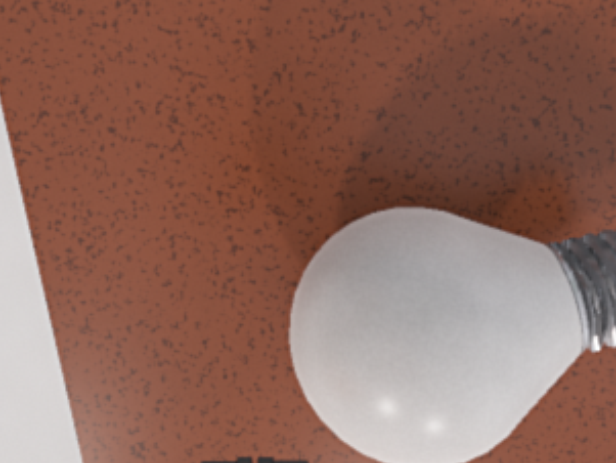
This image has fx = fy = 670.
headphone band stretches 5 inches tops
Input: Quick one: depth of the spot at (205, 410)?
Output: 8 inches
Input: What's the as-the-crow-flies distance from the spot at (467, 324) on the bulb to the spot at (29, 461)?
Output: 5 inches
